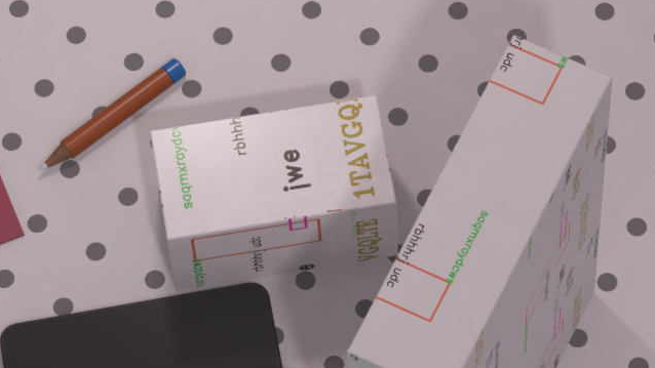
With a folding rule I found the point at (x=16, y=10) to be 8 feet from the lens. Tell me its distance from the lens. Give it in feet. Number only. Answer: 8
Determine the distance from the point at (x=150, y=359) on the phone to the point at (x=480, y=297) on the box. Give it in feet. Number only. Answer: 1
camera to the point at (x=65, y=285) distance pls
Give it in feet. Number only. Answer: 8
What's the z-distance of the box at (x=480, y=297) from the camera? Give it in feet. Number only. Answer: 7
